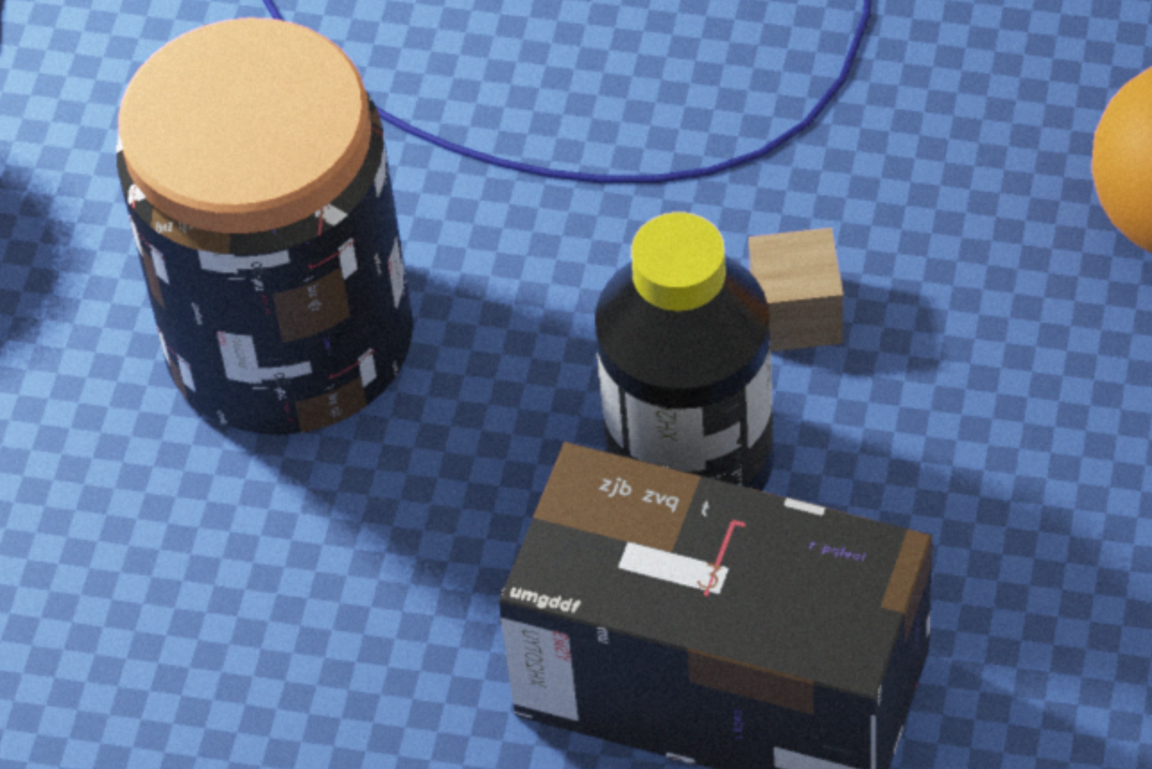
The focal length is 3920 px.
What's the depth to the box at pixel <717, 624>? 1.24 metres
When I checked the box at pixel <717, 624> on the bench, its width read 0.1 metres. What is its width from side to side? 0.1 metres
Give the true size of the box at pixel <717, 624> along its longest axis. 0.14 metres
